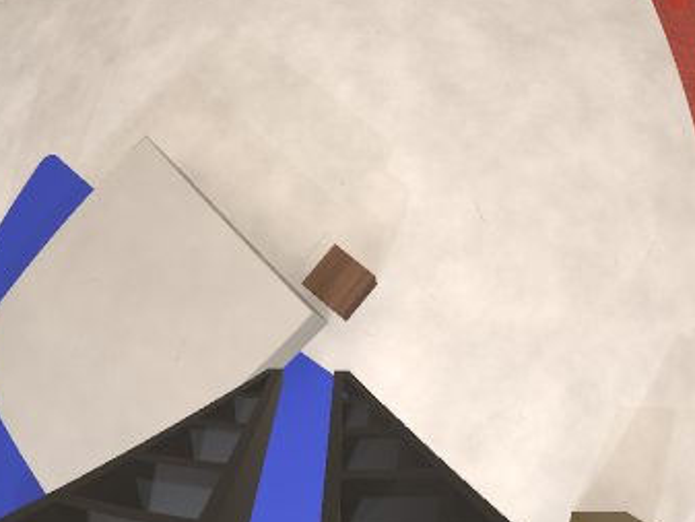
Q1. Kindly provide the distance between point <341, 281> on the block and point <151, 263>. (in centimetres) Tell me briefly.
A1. approx 13 cm

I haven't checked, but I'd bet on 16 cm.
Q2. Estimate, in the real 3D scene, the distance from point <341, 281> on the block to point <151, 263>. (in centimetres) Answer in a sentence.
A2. The distance is about 13 cm.

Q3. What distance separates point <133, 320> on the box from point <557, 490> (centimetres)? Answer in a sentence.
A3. They're about 32.7 cm apart.

